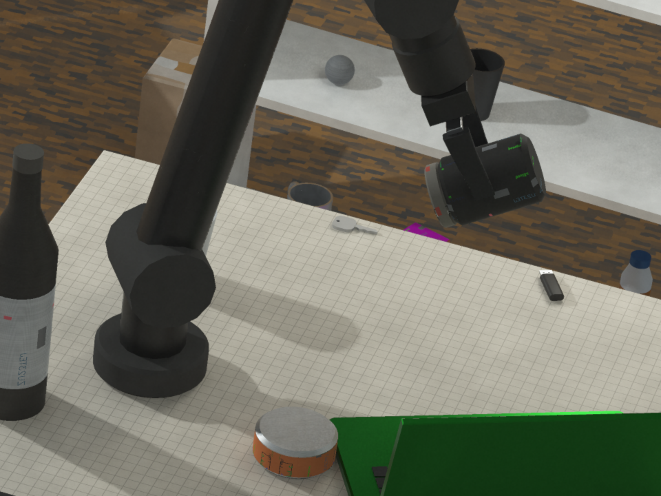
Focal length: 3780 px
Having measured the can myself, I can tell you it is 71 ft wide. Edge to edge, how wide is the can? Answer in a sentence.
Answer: 71 ft can't be right. It looks like about 0.3 ft.
